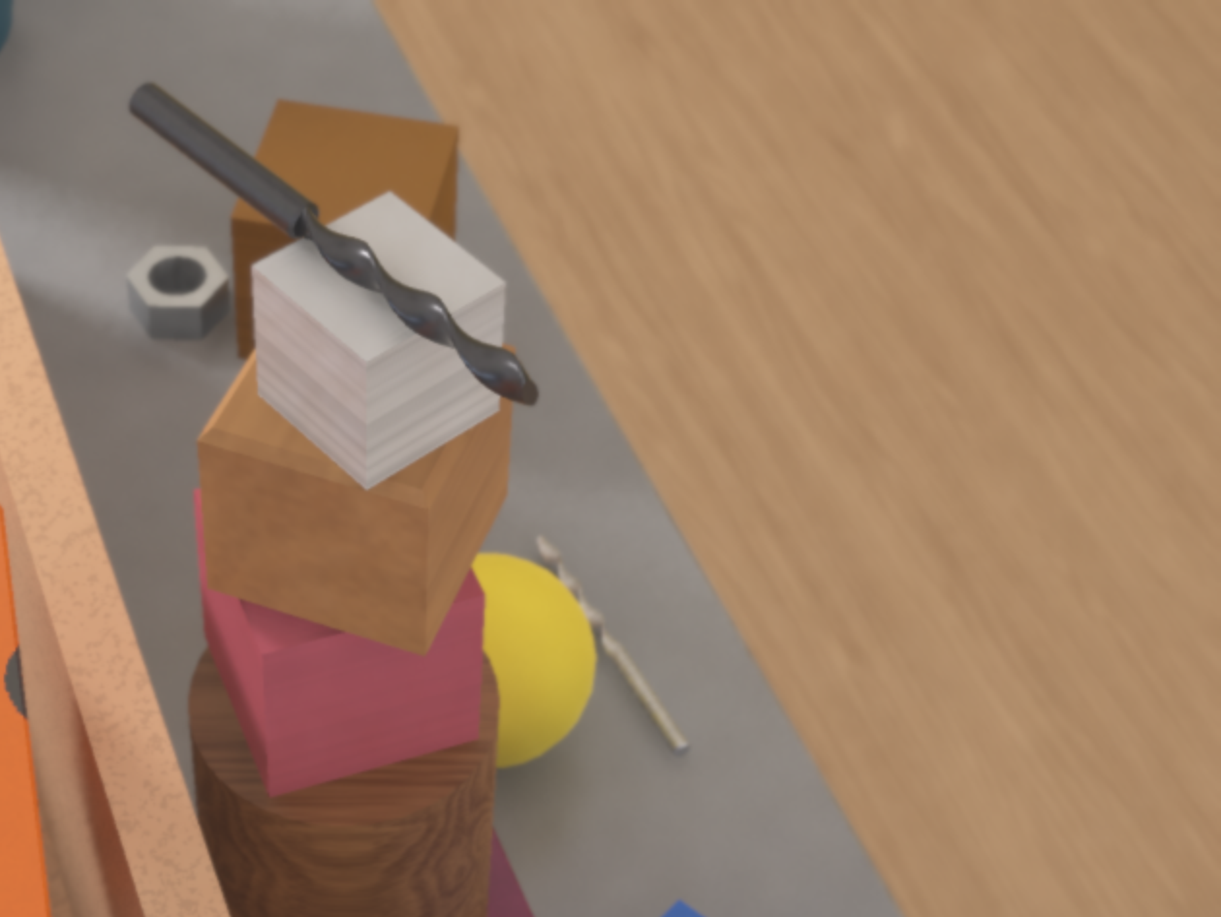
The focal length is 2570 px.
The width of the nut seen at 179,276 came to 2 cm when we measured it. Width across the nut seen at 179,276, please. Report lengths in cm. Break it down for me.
Physical span ≈ 2.0 cm, as given
Answer: 2.0 cm
